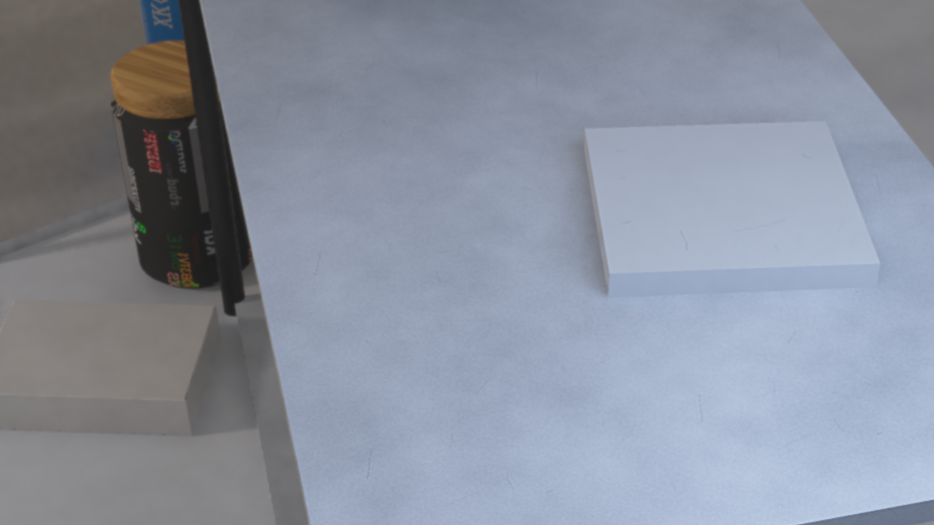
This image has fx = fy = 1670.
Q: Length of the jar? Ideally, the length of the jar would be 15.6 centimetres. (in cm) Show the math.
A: Depth ≈ 93.7 cm
Edges: (143, 46), (179, 287)
Span in the image = sqrt((179 - 143)^2 + (287 - 46)^2) = 244 px
Physical span = depth * span in the image / focal length = 93.7 * 244 / 1670 = 13.7 cm
